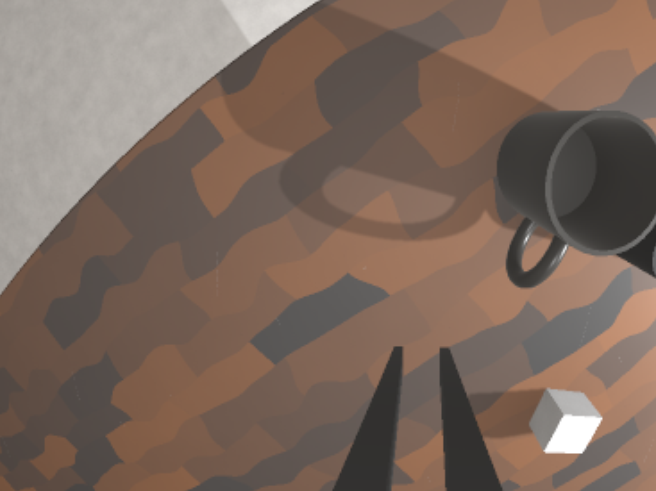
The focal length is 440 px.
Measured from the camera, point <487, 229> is 275 mm away.
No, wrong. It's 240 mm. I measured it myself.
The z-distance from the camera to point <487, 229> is 240 mm.
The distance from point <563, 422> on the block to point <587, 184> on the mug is 153 mm.
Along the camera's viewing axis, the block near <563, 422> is 238 mm out.
